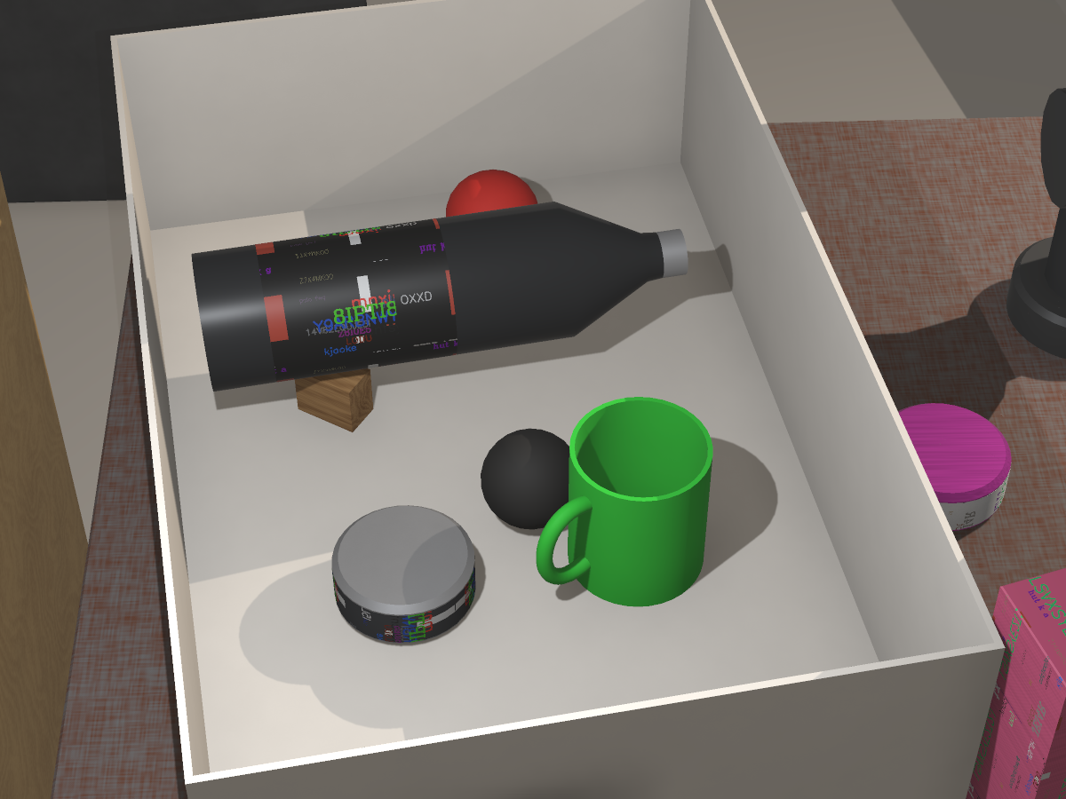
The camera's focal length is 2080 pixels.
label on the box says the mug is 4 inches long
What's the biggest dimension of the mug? 4 inches.
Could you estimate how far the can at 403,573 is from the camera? Around 39.1 inches.
